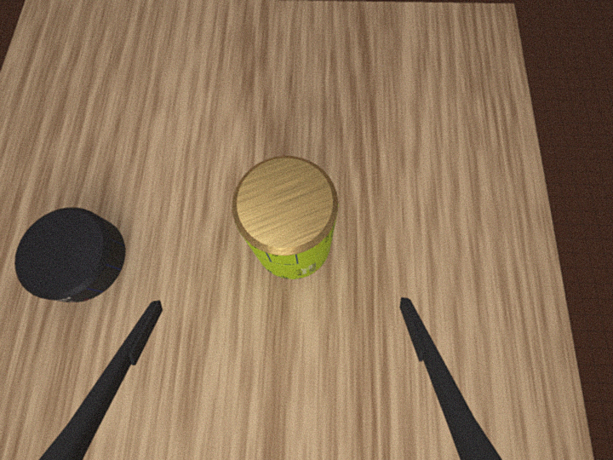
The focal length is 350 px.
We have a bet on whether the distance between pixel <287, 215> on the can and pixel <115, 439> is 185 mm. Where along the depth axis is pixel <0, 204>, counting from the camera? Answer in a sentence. Pixel <0, 204> is at a depth of 363 mm.
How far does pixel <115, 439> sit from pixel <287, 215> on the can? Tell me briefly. Straight-line distance, pixel <287, 215> on the can to pixel <115, 439>: 247 mm.
